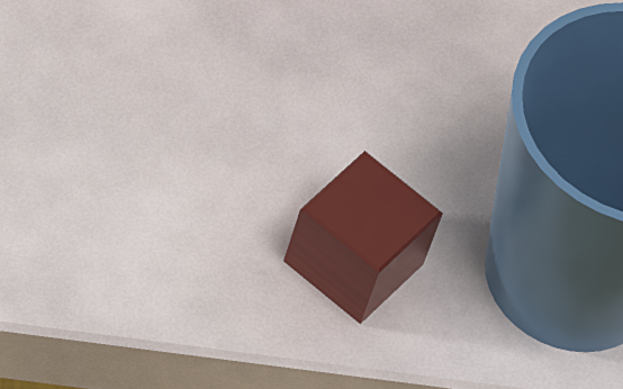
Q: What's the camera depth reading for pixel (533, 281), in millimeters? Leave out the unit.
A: 1044
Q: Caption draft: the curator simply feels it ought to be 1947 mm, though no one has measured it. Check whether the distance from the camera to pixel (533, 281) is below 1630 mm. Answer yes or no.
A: Yes
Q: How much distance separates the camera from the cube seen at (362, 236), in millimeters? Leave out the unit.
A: 1042
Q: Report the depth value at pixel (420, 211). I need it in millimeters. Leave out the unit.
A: 1051
